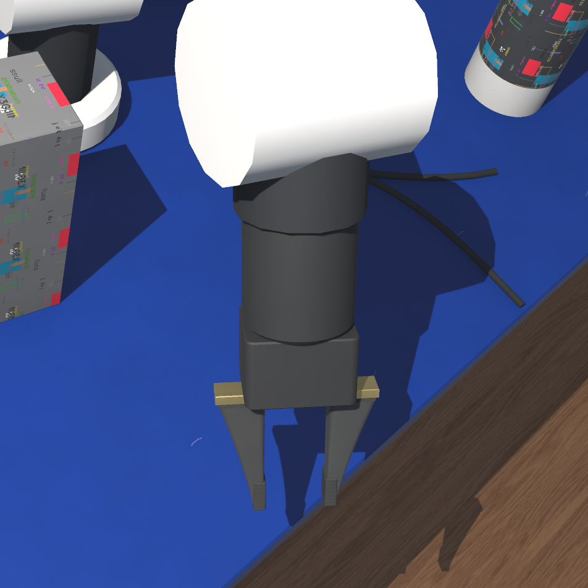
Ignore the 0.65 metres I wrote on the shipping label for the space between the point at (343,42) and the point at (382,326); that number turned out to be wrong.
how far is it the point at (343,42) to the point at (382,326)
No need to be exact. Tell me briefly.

Roughly 0.42 metres.

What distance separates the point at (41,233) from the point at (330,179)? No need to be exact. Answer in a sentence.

I'd say 0.29 metres.

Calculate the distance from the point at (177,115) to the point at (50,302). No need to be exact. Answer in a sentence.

That's roughly 0.25 metres.

